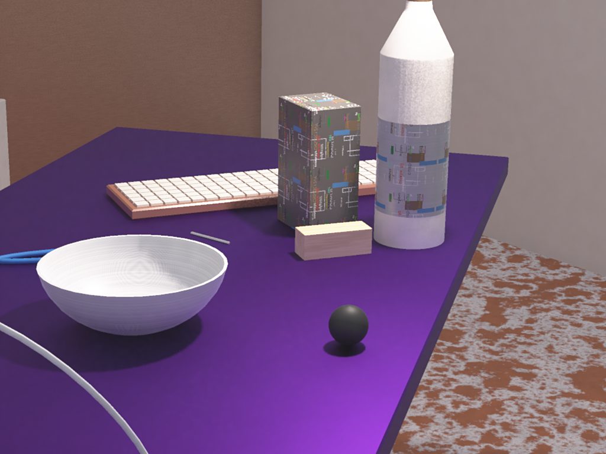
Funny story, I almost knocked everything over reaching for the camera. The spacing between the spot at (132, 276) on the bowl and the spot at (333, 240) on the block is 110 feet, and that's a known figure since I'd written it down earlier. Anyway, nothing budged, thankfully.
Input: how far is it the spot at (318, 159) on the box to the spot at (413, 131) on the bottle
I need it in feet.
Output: 0.4 feet
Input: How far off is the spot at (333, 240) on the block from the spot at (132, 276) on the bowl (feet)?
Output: It looks closer to 0.9 feet, so I'd double-check that 110 feet.
